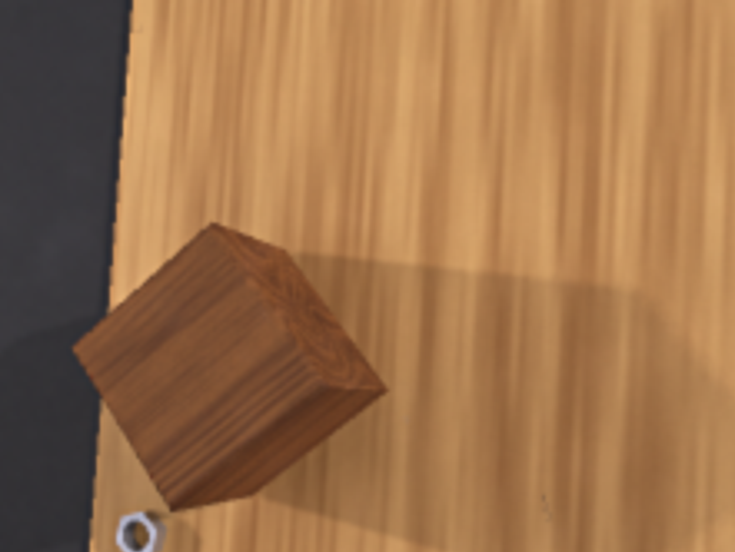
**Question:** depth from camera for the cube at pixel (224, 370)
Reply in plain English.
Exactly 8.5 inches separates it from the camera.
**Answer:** No need to estimate: it's 8.5 inches.

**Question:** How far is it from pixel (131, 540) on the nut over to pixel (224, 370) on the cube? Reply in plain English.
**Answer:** 3.3 inches

